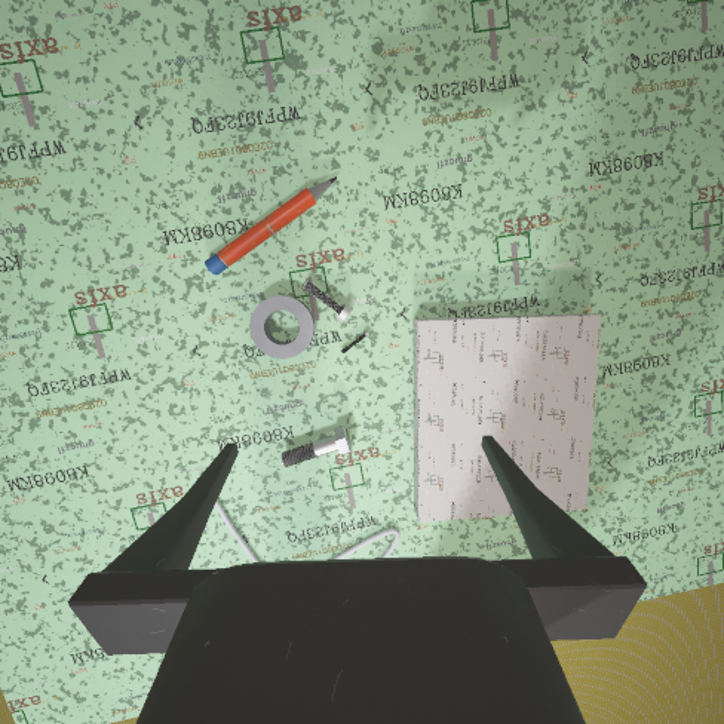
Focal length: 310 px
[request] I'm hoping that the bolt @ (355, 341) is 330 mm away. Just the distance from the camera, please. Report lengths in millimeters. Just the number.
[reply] 303
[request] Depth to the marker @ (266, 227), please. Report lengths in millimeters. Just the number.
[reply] 267
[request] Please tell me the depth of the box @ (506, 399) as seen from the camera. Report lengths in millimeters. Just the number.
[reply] 307
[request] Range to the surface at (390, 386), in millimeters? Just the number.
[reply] 320
